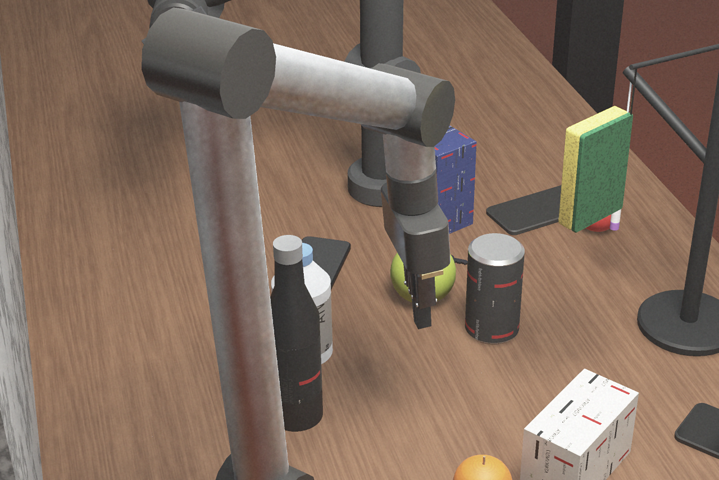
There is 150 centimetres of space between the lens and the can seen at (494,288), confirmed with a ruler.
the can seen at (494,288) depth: 150 centimetres
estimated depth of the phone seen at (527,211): 178.7 centimetres
